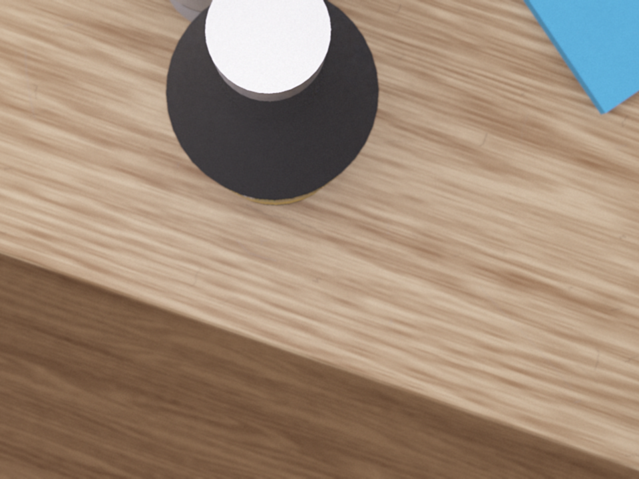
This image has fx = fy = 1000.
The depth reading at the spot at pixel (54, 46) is 53 centimeters.
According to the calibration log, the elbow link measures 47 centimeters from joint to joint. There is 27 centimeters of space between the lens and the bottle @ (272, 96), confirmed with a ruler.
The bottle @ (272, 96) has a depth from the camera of 27 centimeters.
